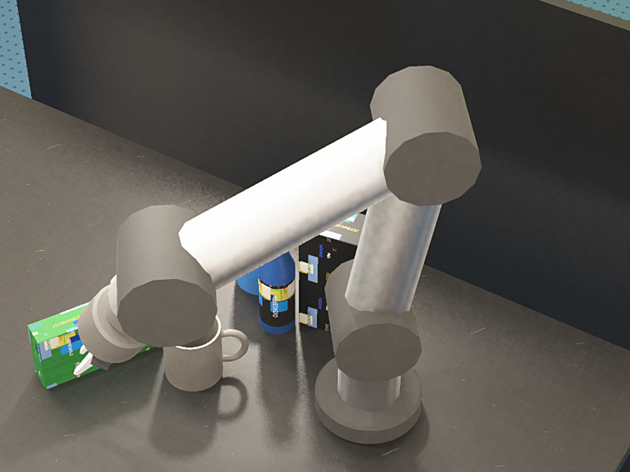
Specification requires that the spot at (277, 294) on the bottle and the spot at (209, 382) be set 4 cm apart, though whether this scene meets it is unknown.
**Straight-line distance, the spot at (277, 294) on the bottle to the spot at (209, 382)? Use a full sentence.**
Measured in 3D, the distance from the spot at (277, 294) on the bottle to the spot at (209, 382) is 15 cm.

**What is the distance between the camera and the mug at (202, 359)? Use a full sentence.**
In camera coordinates, the mug at (202, 359) has a depth of 200 cm.

